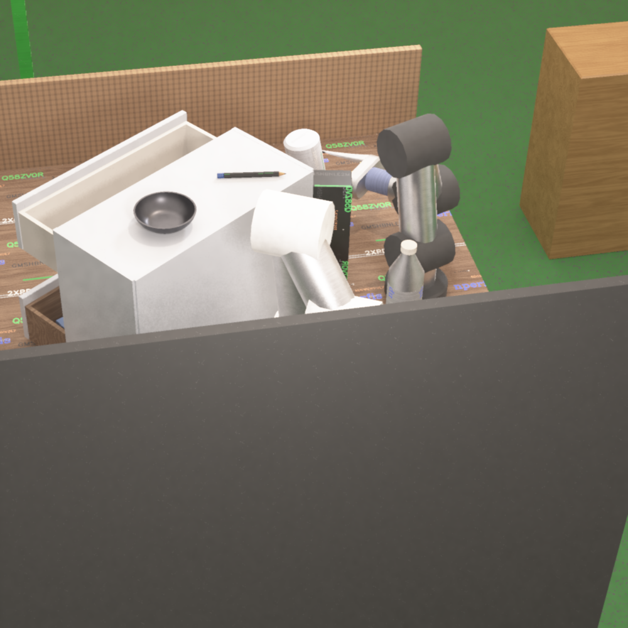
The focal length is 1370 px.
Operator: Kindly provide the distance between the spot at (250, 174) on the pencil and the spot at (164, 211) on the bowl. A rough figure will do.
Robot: About 0.2 meters.
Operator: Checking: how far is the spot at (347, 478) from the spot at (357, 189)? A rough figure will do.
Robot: About 1 meter.
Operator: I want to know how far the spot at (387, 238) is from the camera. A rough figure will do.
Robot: About 2.7 meters.
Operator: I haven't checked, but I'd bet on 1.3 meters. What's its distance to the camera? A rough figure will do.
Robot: About 2.7 meters.
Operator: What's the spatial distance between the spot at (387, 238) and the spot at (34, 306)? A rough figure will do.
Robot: About 0.7 meters.
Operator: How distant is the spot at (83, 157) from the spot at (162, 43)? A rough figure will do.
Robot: About 2 meters.
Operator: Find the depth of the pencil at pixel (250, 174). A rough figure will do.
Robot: About 2.5 meters.
